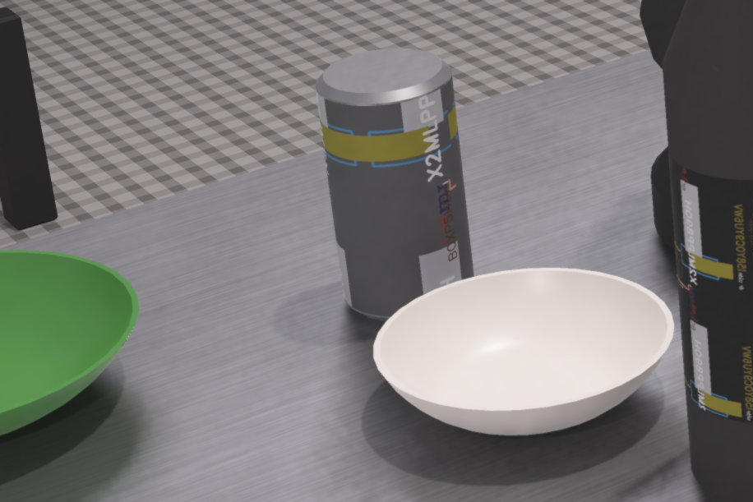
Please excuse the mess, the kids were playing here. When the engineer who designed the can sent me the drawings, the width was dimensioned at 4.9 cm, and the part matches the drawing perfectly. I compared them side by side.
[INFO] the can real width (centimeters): 4.9
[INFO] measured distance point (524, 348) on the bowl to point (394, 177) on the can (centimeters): 7.8
